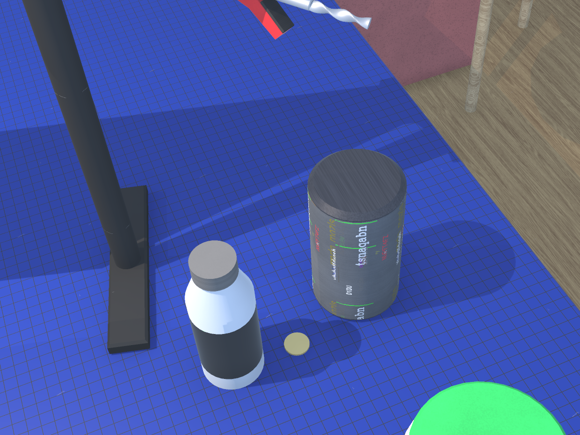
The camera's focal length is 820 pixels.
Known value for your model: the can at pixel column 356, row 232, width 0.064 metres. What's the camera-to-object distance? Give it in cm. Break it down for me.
True size ≈ 6.4 cm, as given
Edges: (310, 234), (402, 234)
Size in the image = 402 - 310 = 92 px
Depth = focal length * true size / size in the image = 820 * 6.4 / 92 = 57.0 cm
